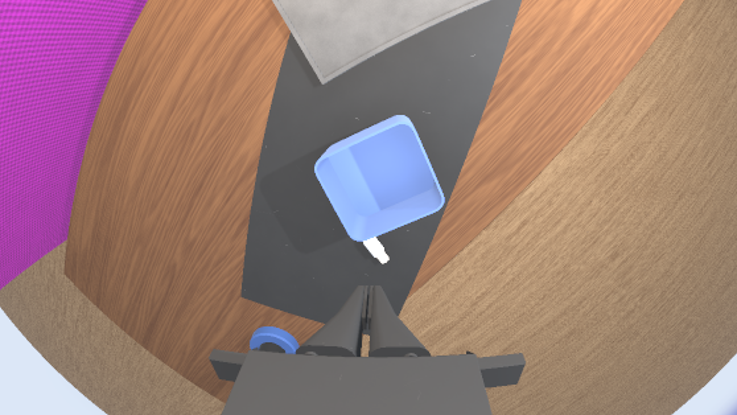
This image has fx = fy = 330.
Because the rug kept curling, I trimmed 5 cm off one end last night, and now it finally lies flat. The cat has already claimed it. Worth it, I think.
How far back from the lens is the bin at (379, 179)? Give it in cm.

41

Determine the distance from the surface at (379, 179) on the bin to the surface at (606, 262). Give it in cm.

155

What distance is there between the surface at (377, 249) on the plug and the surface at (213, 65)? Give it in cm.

33

